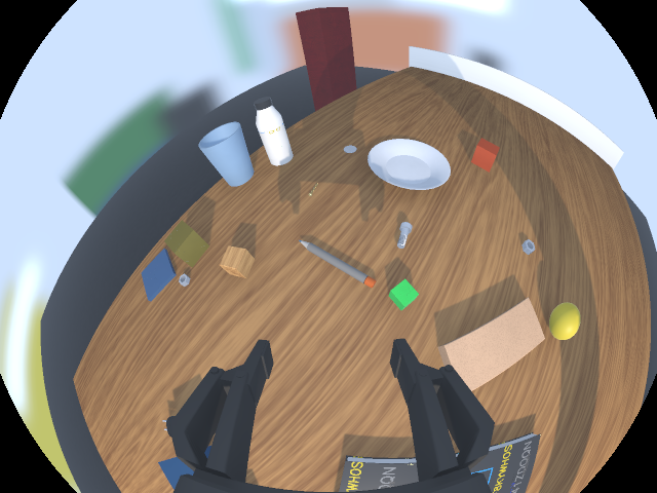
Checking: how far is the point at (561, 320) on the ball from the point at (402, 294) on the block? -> 21.9 cm
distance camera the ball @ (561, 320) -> 14.5 cm
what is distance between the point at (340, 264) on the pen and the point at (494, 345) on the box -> 20.3 cm
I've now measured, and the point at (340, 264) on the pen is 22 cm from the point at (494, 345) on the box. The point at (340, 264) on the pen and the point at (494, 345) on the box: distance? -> 22 cm
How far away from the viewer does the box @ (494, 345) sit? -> 18.3 cm
